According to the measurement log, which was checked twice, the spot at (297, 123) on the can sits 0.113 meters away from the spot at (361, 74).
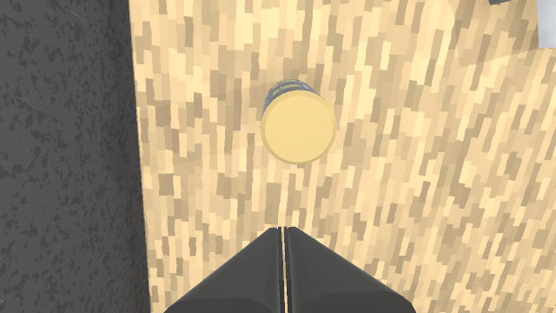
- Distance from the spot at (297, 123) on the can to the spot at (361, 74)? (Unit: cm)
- 11.3 centimeters
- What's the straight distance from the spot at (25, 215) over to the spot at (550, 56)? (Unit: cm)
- 41.8 centimeters
